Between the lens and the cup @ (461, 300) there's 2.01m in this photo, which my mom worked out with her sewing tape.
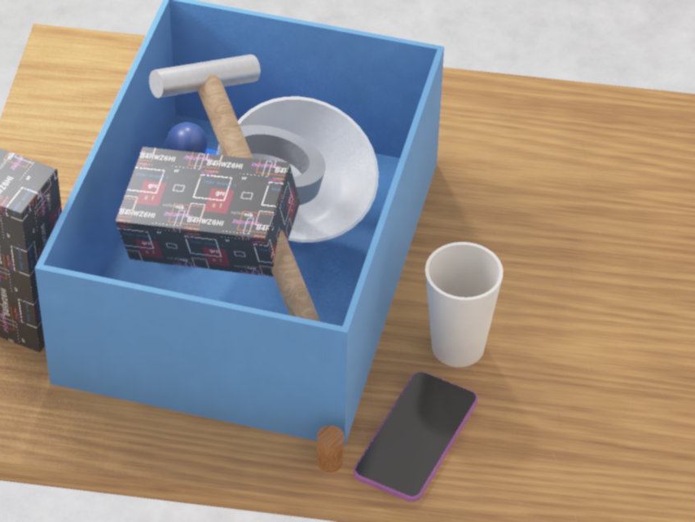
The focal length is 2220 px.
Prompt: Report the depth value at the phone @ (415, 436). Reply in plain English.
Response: That's 2.03m.

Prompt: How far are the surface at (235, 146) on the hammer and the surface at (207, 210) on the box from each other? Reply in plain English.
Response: I get 0.07m.

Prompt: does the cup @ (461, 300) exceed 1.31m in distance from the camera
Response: yes

